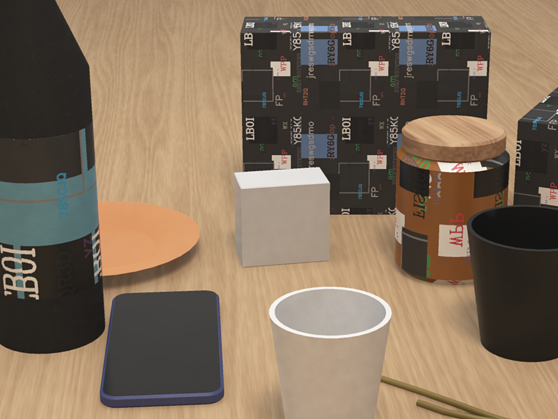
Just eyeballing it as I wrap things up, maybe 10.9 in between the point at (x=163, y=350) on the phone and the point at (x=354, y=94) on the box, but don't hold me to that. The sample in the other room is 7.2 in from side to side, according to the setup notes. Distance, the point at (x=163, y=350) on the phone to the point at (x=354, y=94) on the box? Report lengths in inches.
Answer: ~12.7 in
